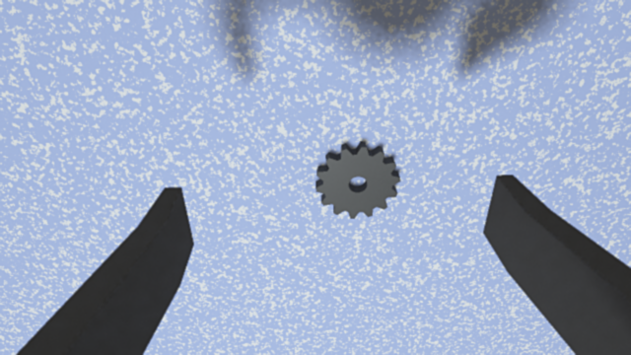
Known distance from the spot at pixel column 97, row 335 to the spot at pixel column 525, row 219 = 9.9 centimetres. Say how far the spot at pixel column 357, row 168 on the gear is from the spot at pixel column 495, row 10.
9.2 centimetres.
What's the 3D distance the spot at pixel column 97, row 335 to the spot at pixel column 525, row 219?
9.9 centimetres.
